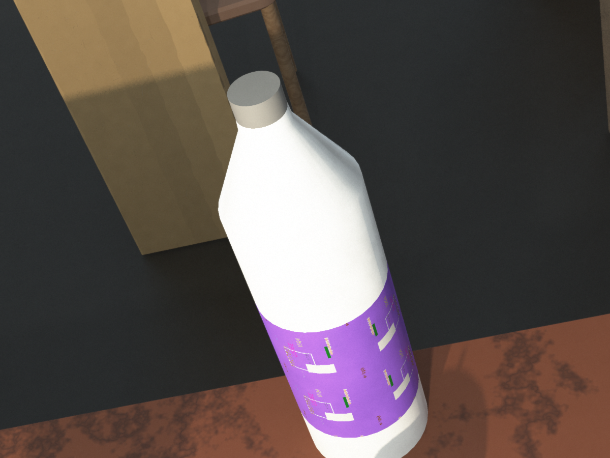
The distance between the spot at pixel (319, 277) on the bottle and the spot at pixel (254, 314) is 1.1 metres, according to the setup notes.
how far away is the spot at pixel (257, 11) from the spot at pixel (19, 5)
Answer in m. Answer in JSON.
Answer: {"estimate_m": 0.79}
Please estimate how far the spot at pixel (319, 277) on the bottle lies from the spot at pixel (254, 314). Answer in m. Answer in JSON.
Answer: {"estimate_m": 1.1}
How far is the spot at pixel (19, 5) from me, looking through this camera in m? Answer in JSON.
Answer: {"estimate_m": 1.39}
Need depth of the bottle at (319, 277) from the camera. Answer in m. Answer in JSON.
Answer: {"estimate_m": 0.47}
